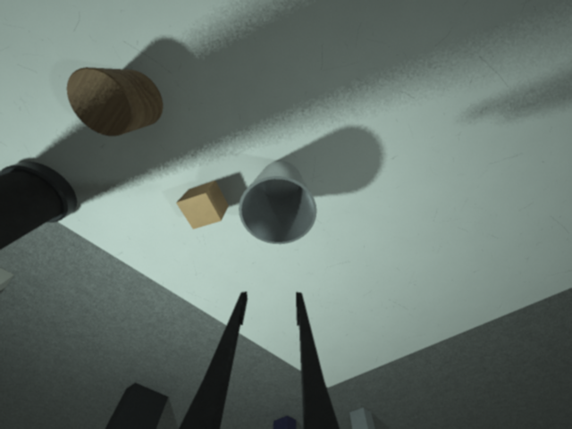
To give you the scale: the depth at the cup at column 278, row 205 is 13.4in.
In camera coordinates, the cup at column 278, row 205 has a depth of 13.4in.
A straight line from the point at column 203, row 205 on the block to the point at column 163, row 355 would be 78.2in long.
